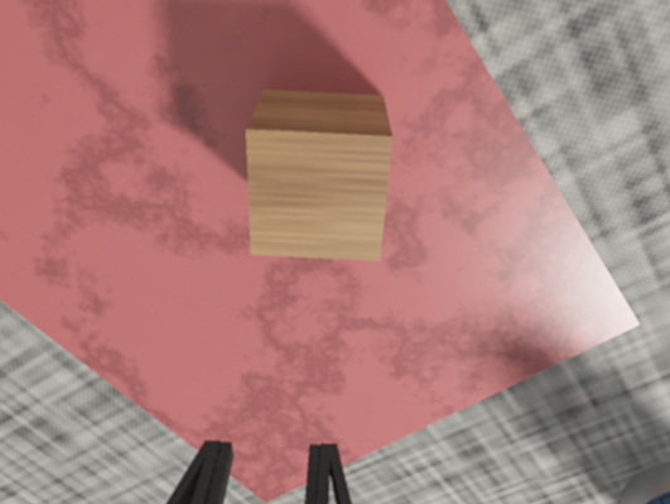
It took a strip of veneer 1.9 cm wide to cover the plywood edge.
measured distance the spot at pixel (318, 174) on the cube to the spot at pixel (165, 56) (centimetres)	7
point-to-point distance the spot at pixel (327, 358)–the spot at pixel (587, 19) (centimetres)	16
